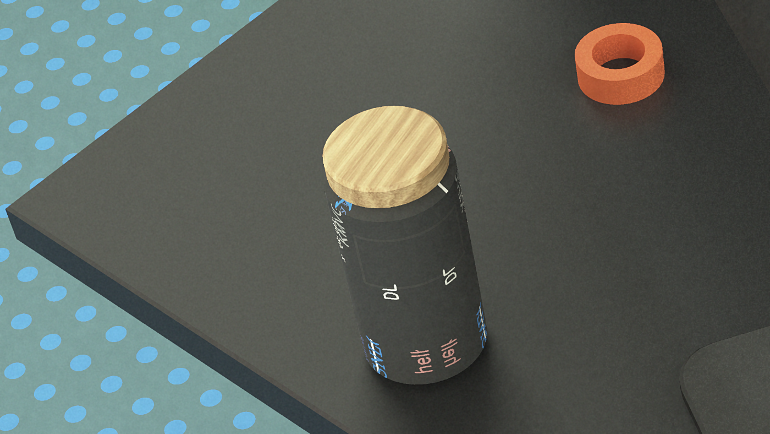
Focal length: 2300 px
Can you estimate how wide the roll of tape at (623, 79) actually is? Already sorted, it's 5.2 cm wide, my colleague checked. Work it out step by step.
Real size ≈ 5.2 cm (given)
Answer: 5.2 cm
